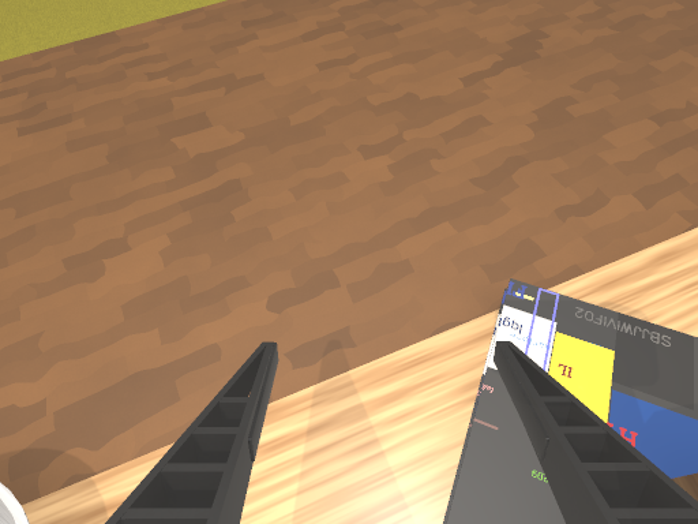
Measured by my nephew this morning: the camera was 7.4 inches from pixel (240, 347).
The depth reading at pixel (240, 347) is 7.4 inches.
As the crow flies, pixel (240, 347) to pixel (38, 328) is 3.7 inches.
